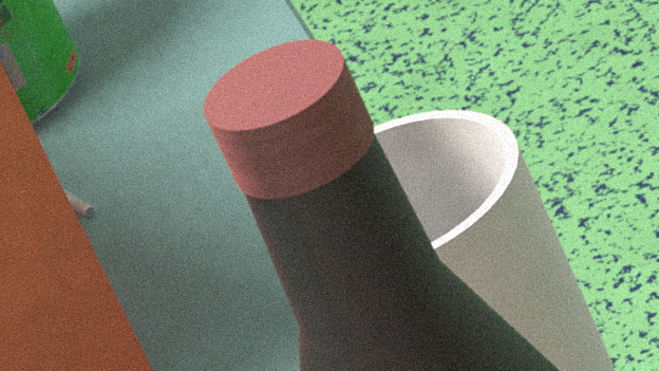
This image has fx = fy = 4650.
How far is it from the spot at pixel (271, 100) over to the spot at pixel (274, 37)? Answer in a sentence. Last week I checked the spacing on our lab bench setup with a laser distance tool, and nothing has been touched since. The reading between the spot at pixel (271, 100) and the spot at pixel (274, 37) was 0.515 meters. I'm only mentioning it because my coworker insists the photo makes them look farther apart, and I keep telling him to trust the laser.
A straight line from the spot at pixel (271, 100) to the spot at pixel (274, 37) would be 0.515 meters long.

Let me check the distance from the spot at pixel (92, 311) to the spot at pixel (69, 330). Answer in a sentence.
The Euclidean distance from the spot at pixel (92, 311) to the spot at pixel (69, 330) measures 0.007 meters.

